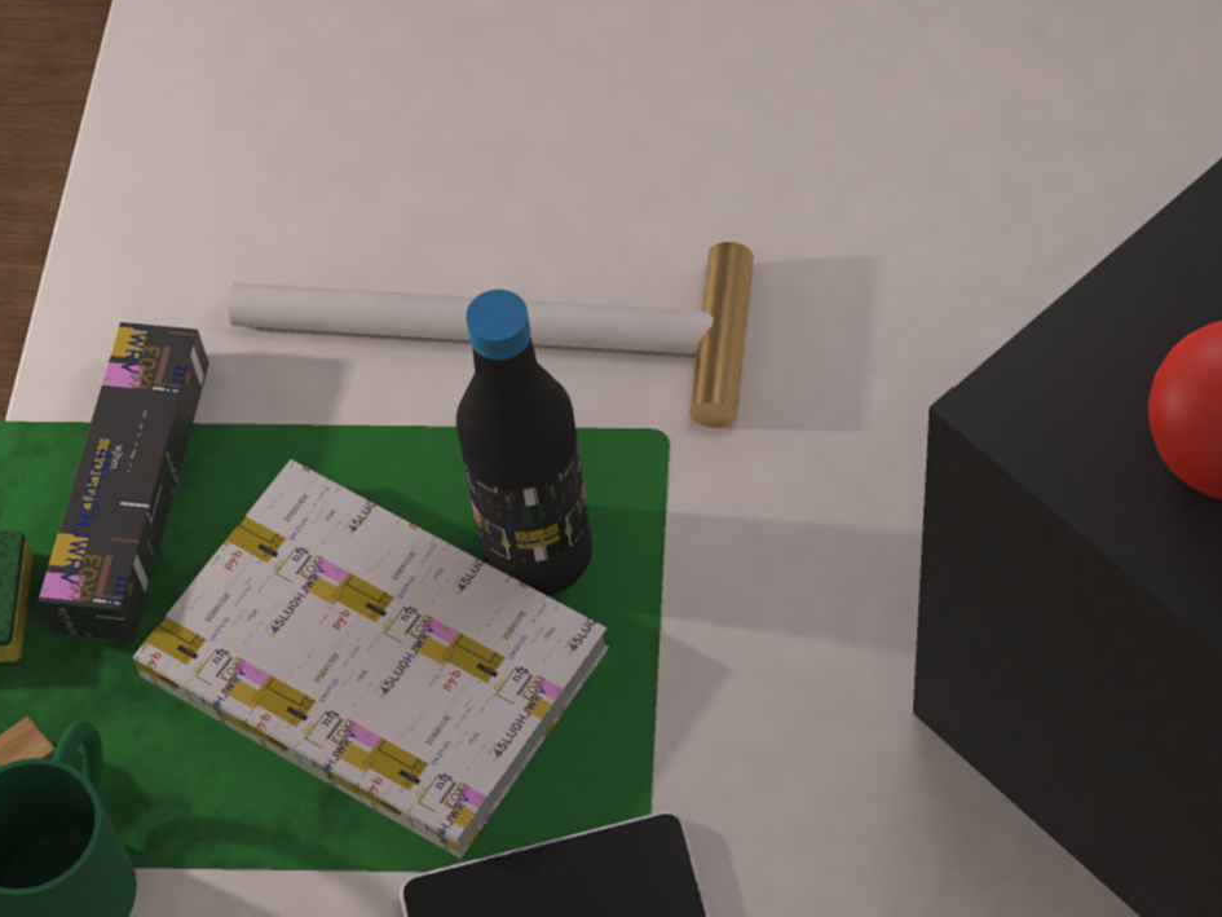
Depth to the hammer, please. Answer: 165 cm
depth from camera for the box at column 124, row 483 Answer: 158 cm
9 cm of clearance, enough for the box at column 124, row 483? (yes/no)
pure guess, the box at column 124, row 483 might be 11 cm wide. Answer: Yes
